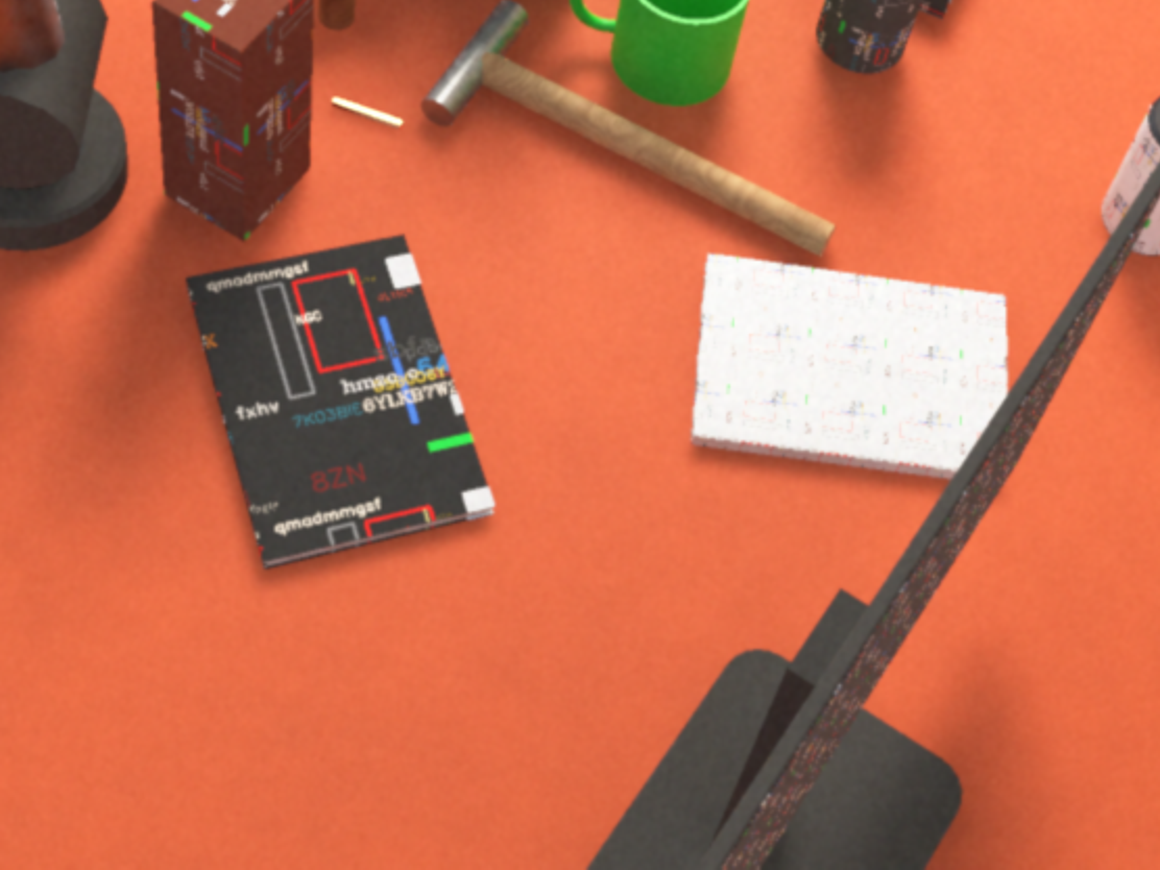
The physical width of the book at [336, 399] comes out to 0.15 m.
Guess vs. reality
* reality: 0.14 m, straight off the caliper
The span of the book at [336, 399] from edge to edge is 0.14 m.
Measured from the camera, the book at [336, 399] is 1.44 m away.
